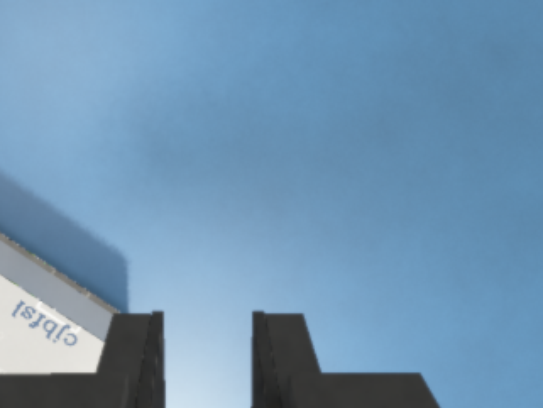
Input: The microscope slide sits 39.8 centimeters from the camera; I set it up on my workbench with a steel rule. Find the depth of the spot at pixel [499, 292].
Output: 26.6 centimeters
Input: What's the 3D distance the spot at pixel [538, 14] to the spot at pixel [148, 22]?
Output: 12.7 centimeters
